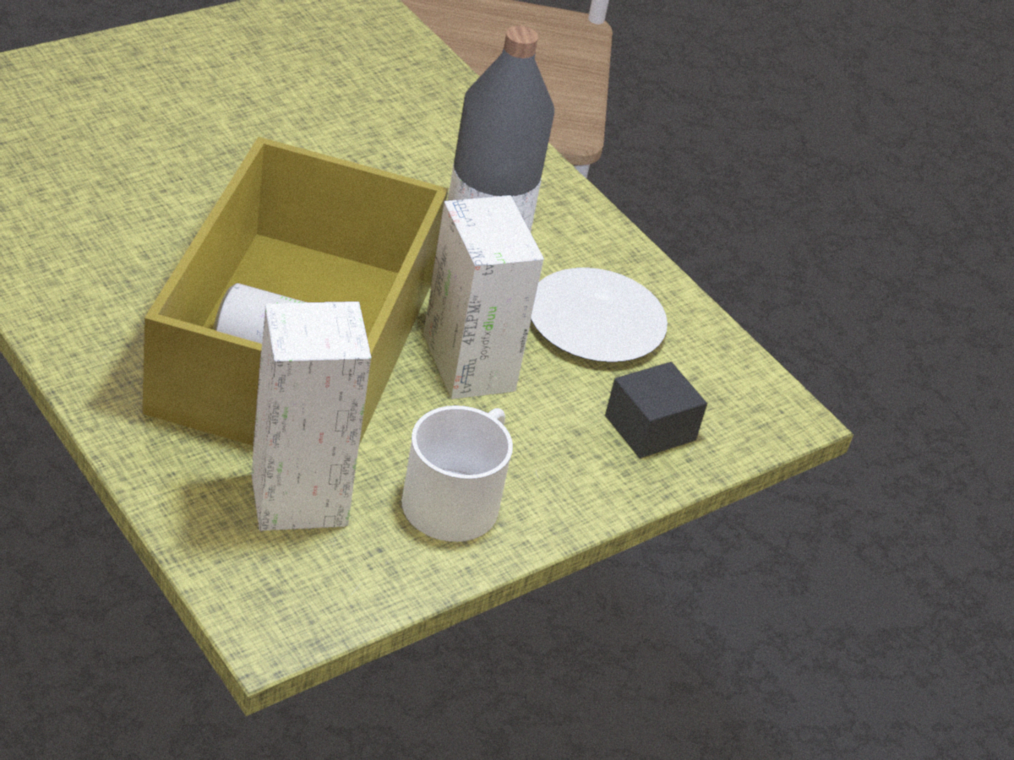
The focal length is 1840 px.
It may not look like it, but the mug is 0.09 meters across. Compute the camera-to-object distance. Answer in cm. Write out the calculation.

Actual size ≈ 9.0 cm (your figure)
Edges: (408, 464), (505, 480)
Size in pixels = √((505 − 408)² + (480 − 464)²) = 98 px
Depth = focal length × actual size ÷ size in pixels = 1840 × 9.0 ÷ 98 = 169.0 cm
